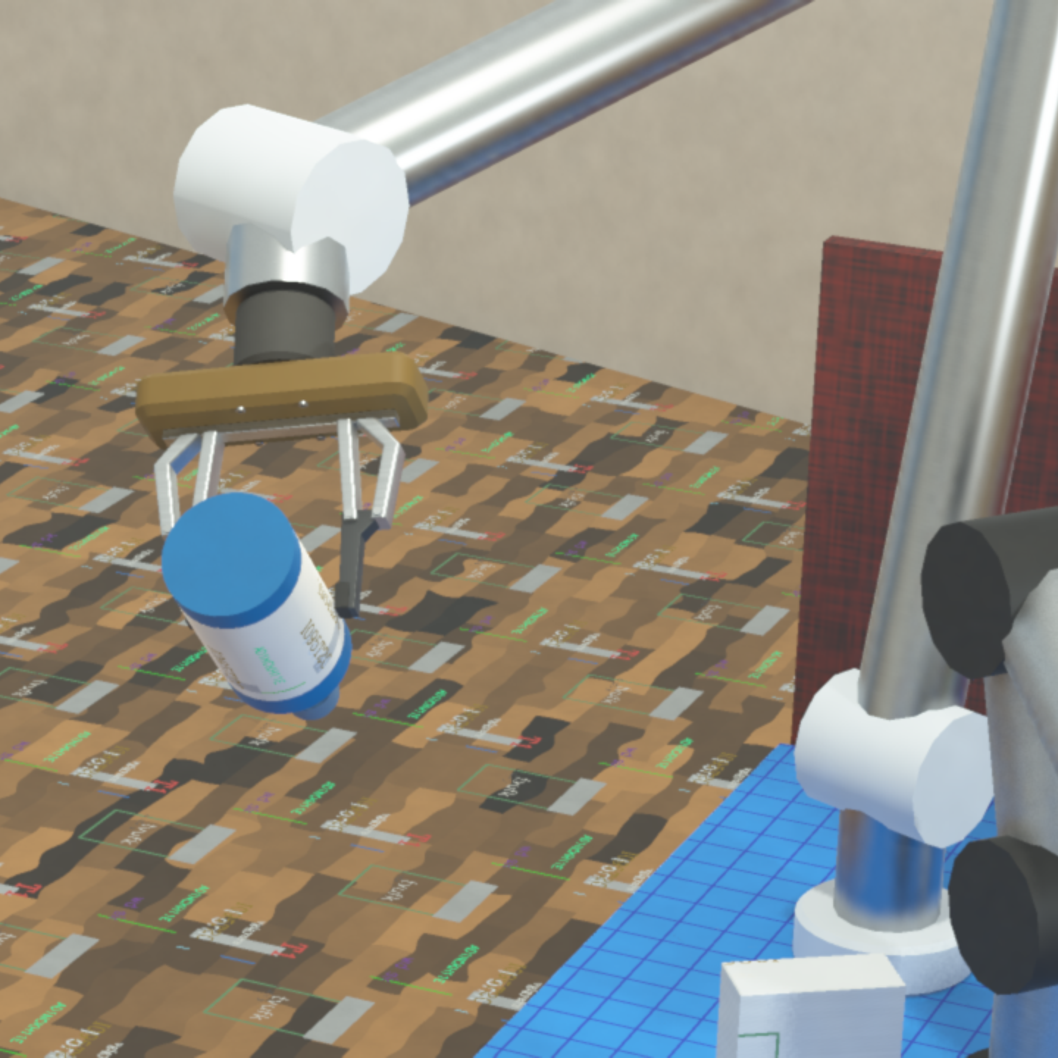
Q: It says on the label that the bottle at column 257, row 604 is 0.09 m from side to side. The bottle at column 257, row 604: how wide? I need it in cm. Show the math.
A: Real span = 9.0 cm (as stated)
Answer: 9.0 cm
